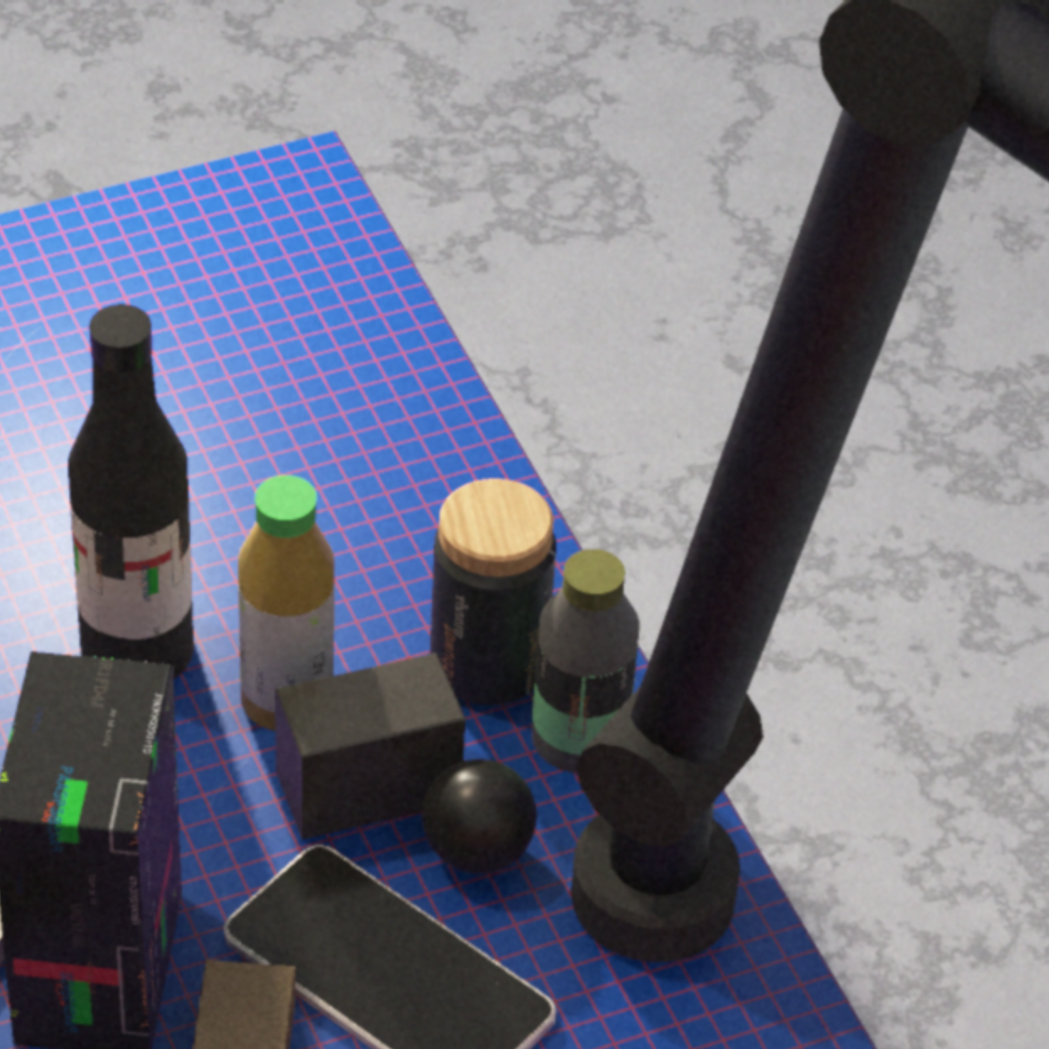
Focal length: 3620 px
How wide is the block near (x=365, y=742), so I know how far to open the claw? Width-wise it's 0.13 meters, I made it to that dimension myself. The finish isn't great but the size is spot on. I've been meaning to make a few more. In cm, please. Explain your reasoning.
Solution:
Physical size = 13.0 cm (your figure)
There's nothing to calculate: the width is 13.0 cm.
